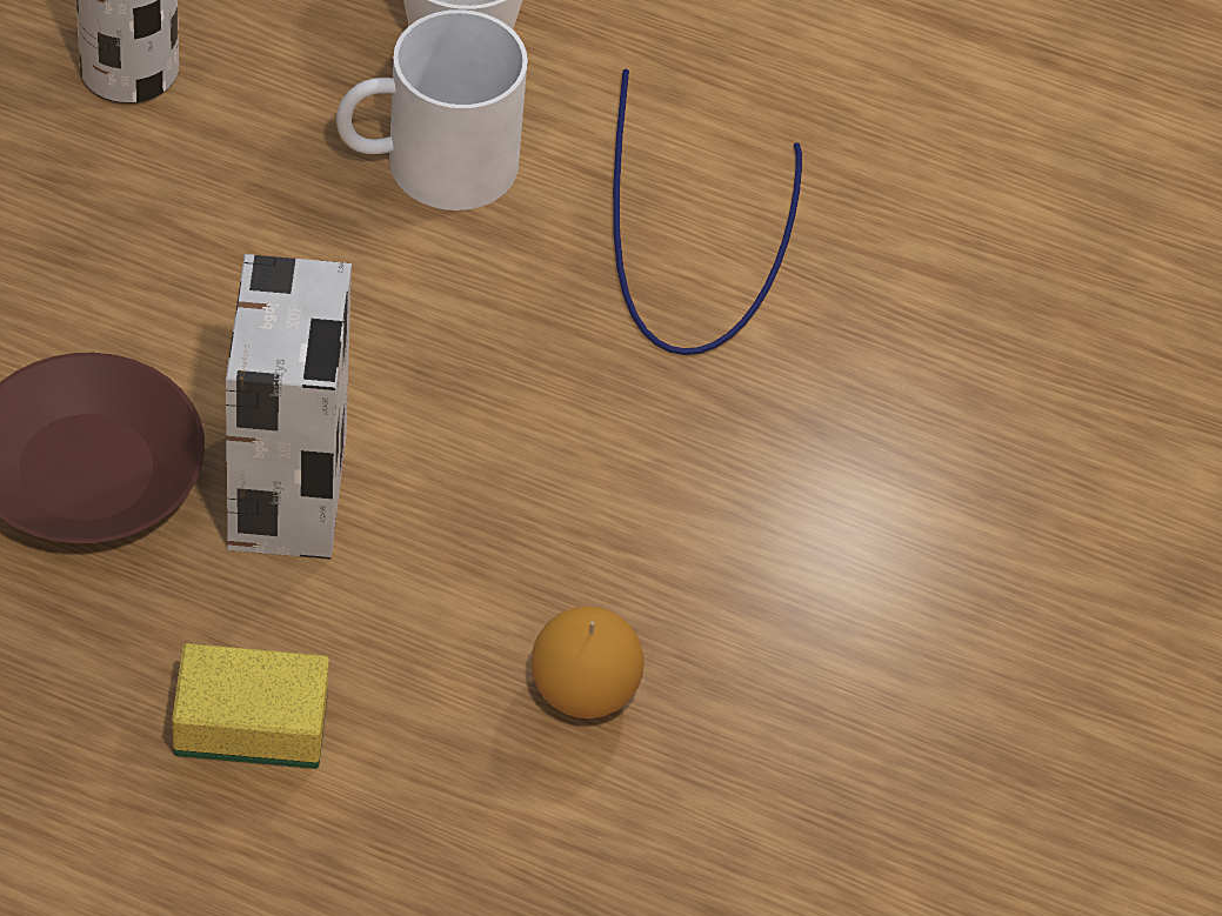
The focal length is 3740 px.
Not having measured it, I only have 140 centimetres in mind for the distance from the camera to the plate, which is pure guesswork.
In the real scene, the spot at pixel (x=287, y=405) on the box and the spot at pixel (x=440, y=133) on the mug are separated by 30 centimetres, point to point.
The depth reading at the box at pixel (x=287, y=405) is 214 centimetres.
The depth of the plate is 230 centimetres.
